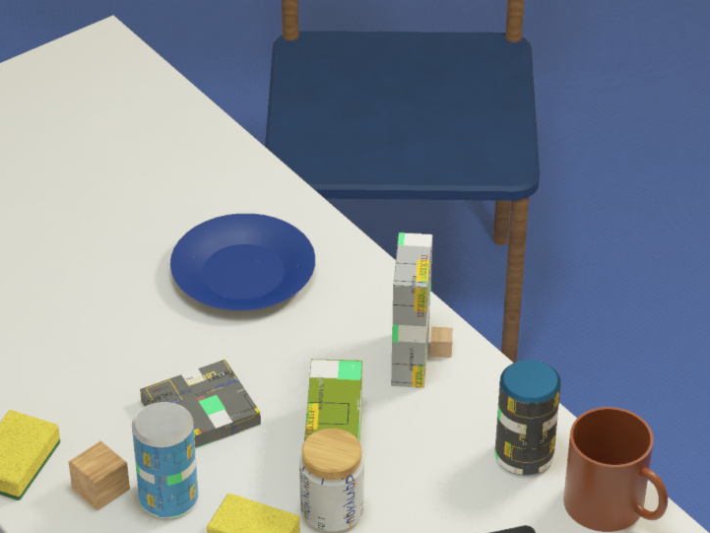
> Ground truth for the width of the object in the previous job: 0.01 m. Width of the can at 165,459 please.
roughly 0.06 m
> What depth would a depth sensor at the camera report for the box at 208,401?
roughly 2.49 m
